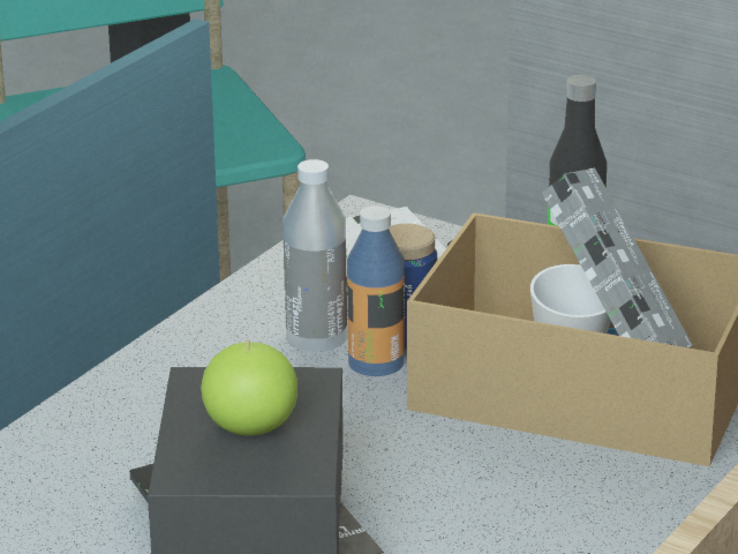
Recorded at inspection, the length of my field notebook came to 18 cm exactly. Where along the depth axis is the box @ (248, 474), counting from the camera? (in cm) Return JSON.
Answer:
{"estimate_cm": 196}
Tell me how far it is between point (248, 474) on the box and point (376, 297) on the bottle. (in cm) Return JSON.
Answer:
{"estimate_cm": 37}
